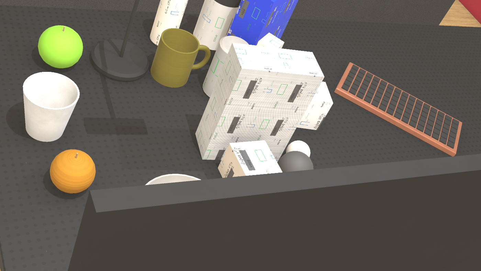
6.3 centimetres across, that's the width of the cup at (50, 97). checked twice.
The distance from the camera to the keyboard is 117 centimetres.
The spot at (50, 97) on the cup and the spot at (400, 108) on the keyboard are 62.6 centimetres apart.
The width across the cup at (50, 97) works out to 6.3 centimetres.
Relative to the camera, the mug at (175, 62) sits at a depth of 98.4 centimetres.
